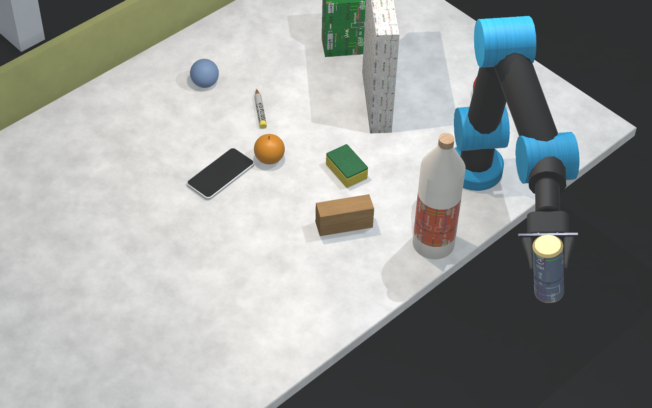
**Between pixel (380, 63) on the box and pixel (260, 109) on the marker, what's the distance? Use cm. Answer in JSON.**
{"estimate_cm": 33}

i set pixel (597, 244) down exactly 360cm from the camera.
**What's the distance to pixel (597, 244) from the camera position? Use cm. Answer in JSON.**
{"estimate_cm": 360}

